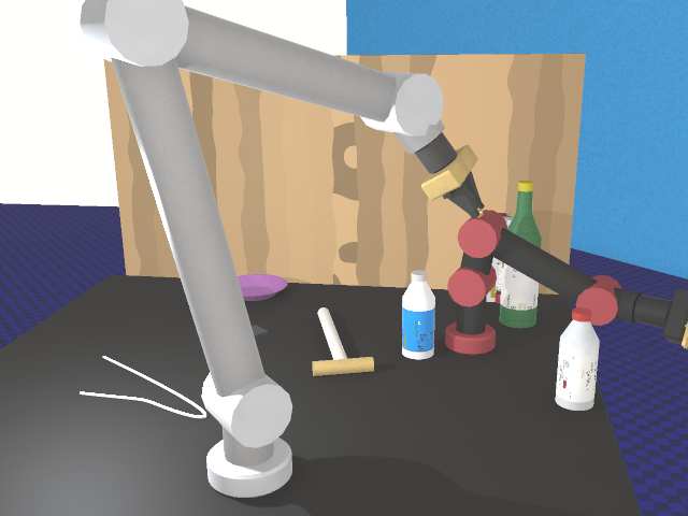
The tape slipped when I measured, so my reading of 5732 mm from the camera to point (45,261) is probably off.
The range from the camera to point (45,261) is 4862 mm.
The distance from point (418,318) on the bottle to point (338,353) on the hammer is 163 mm.
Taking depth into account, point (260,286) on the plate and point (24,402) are 667 mm apart.
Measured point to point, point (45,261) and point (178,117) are 4394 mm apart.
